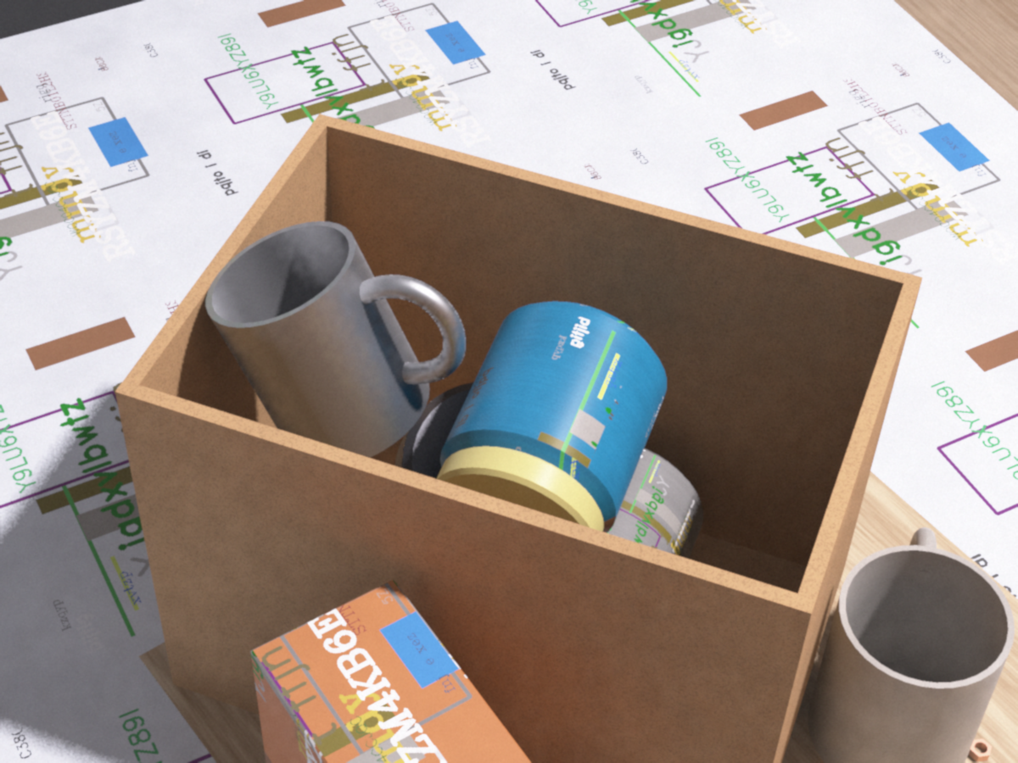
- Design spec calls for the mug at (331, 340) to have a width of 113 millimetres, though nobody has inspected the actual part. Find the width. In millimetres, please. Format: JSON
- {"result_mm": 109}
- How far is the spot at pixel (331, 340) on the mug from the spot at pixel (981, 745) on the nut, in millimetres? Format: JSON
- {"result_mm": 393}
